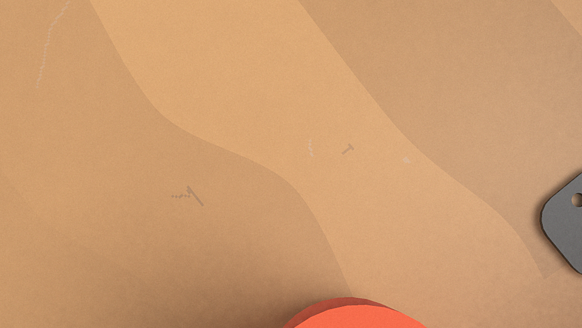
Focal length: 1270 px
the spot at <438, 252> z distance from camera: 36 centimetres.
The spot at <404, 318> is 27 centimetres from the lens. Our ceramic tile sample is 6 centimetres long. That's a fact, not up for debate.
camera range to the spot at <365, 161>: 35 centimetres.
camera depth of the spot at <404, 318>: 27 centimetres.
